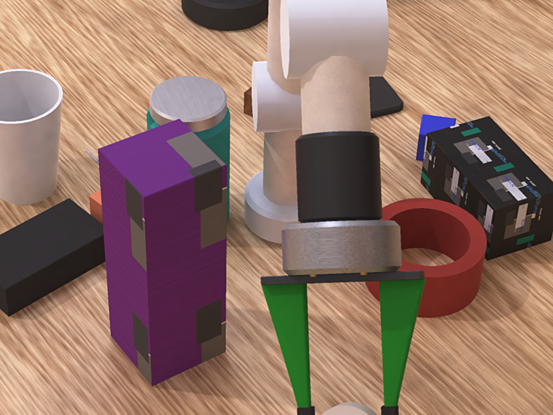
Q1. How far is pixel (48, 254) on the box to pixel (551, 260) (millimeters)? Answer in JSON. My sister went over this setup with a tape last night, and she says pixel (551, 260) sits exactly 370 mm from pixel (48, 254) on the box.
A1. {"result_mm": 370}

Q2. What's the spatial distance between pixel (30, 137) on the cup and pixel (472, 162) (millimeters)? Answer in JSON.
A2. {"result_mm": 328}

